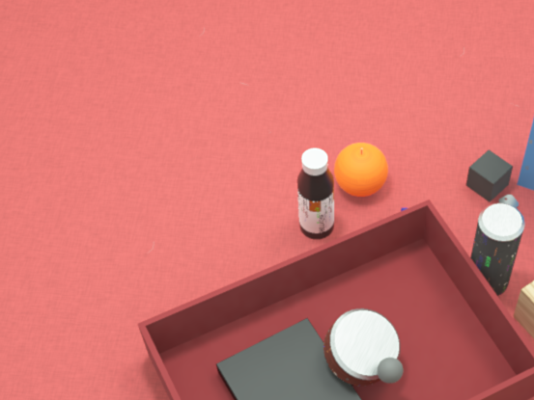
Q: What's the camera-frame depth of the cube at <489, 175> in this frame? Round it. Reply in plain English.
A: 128 centimetres.
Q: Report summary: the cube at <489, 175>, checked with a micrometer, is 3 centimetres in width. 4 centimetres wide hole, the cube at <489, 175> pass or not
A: yes
